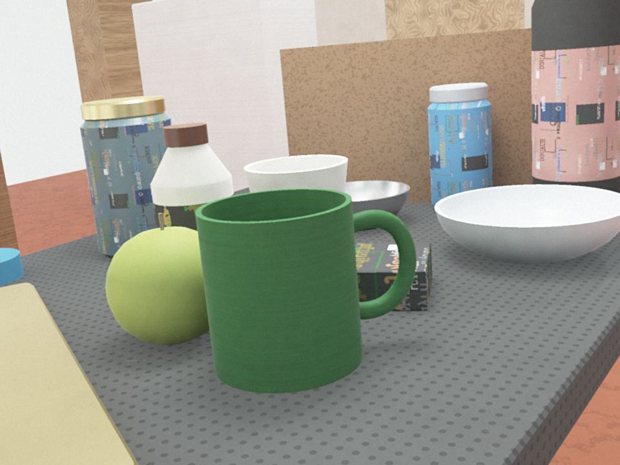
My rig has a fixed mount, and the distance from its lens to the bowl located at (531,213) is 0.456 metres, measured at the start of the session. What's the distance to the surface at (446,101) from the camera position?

0.509 metres.

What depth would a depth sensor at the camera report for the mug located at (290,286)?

0.262 metres.

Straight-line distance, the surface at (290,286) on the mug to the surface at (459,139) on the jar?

0.286 metres.

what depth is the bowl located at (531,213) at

0.456 metres.

